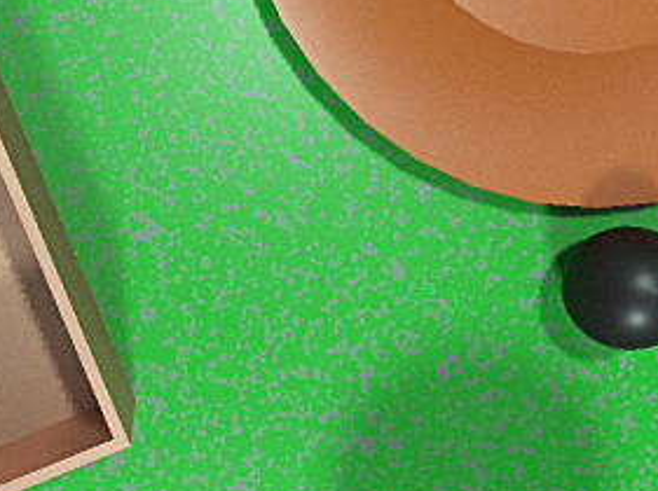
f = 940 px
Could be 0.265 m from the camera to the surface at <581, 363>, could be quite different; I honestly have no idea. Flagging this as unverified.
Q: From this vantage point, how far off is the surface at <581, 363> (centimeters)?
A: 33.6 centimetres
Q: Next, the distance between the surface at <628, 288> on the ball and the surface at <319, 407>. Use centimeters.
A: 10.5 centimetres
